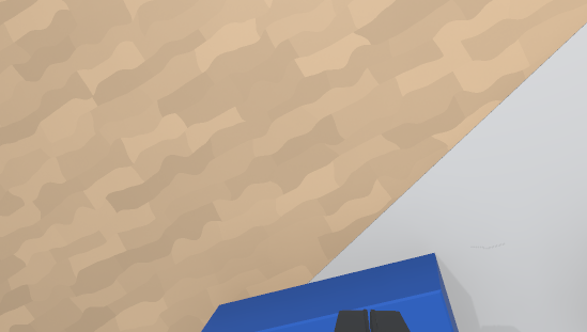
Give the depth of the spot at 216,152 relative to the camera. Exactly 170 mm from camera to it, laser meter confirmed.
The camera is 170 mm from the spot at 216,152.
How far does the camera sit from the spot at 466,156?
That's 154 mm.
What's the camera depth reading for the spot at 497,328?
Depth: 164 mm.
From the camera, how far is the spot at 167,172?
175 mm from the camera.
